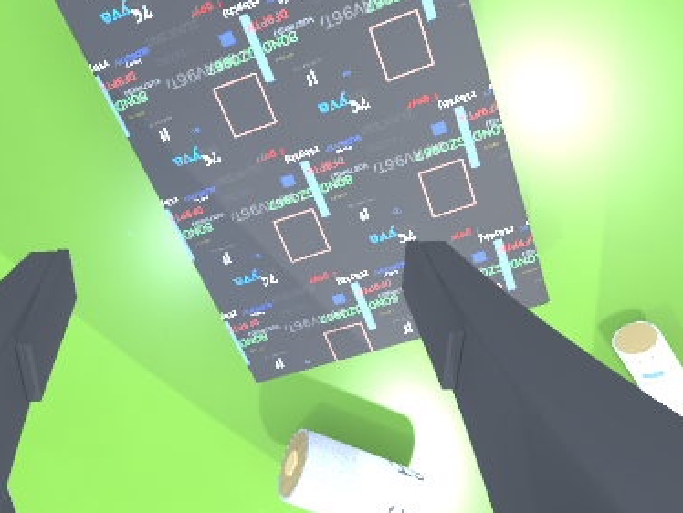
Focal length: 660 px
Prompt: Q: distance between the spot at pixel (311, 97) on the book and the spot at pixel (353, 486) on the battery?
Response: 18.1cm.

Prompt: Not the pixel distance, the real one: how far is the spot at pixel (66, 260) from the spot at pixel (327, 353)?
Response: 16.4cm.

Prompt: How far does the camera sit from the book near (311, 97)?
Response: 21.5cm.

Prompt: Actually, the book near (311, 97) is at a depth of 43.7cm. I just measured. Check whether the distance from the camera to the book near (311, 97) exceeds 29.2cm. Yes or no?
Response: Yes.

